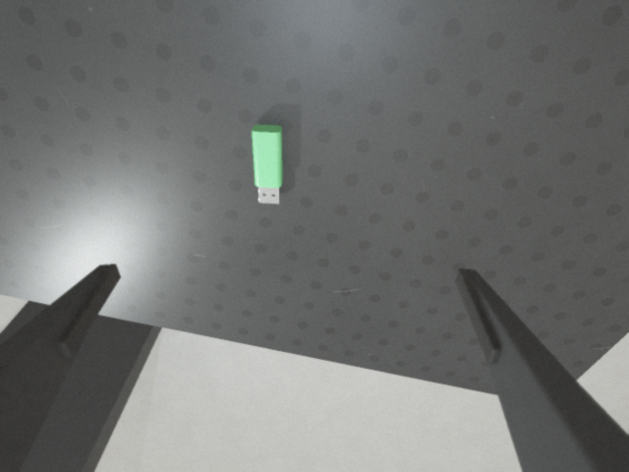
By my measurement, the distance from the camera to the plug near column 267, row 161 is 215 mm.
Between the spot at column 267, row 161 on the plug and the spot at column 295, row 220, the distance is 47 mm.
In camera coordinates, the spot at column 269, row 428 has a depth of 2210 mm.
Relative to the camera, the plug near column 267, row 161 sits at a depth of 215 mm.
